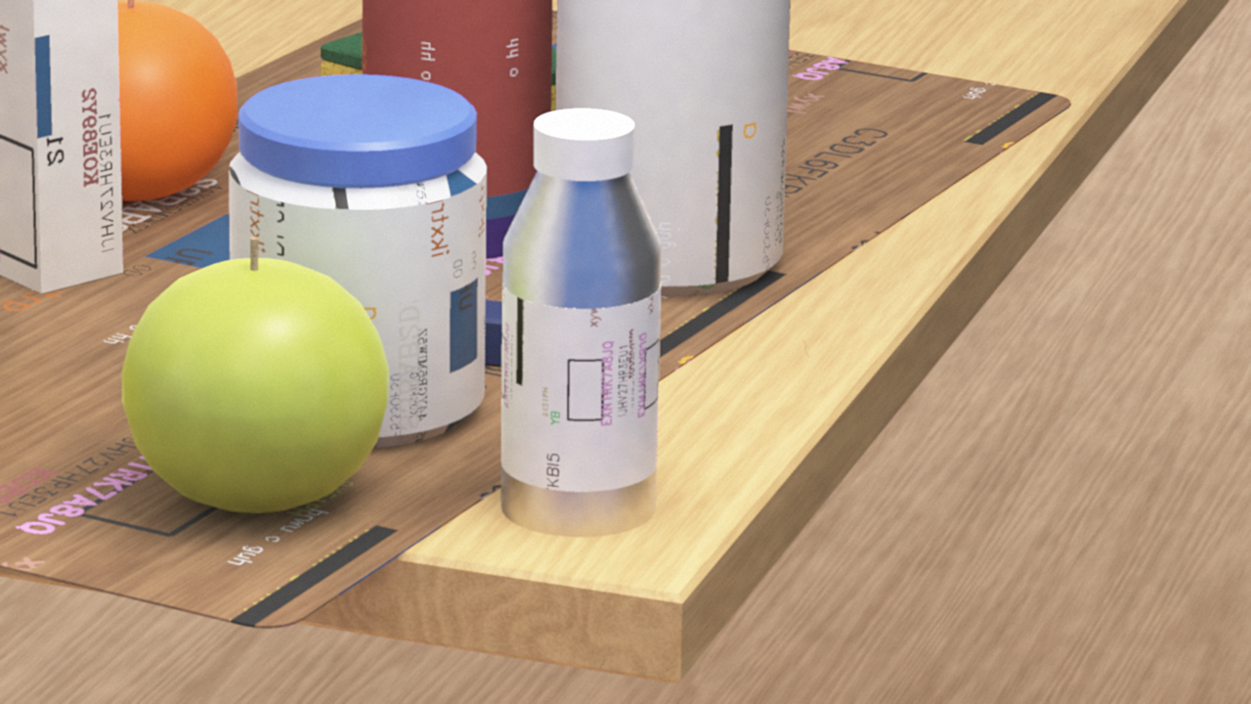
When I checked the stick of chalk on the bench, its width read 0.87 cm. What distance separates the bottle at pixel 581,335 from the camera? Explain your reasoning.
Real size ≈ 4.7 cm
Edges: (503, 321), (659, 324)
Apparent size = √((659 - 503)² + (324 - 321)²) = 156 px
Focal length ≈ 4710 px
Distance from the camera = focal length × real size / apparent size = 4710 × 4.7 / 156 = 141.9 cm
